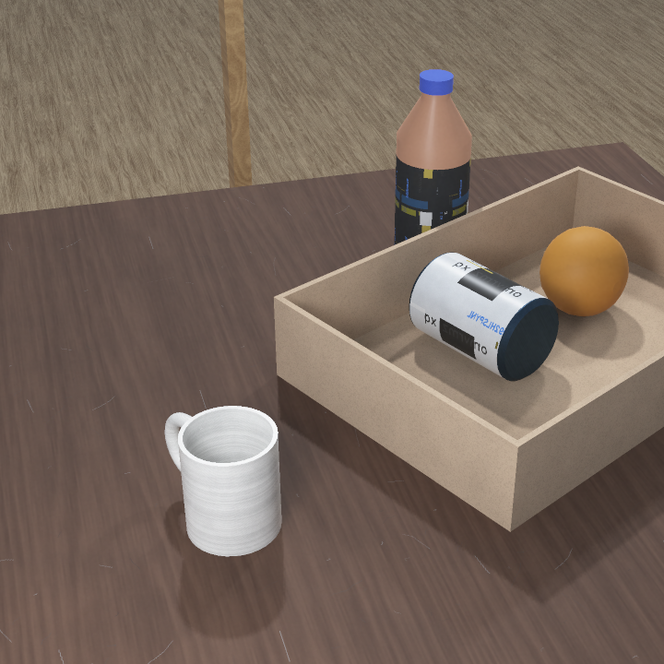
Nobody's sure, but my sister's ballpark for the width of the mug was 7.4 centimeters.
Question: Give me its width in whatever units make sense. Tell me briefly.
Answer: Roughly 6.3 centimeters.

